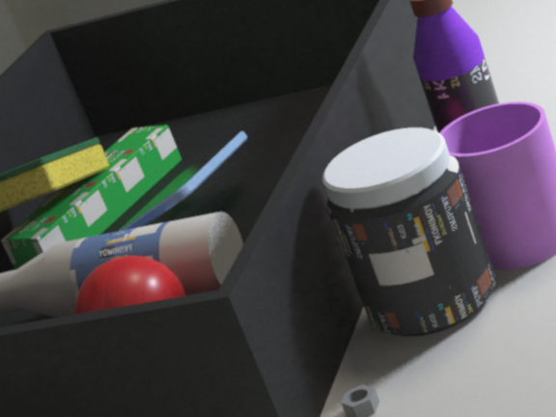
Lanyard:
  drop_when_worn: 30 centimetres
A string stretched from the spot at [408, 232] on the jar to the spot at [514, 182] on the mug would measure 9.1 centimetres.
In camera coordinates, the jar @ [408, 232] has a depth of 89.7 centimetres.
